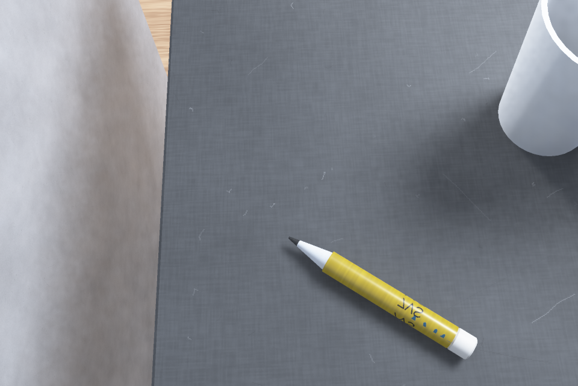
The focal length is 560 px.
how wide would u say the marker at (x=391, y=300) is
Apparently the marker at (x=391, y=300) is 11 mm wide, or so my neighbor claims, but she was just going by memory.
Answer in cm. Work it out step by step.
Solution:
Distance from the camera ≈ 31.7 cm
Edge pixels: (375, 304), (387, 284)
Apparent span = √((387 - 375)² + (304 - 284)²) = 23 px
Physical span = distance from the camera × apparent span / focal length = 31.7 × 23 / 560 = 1.3 cm
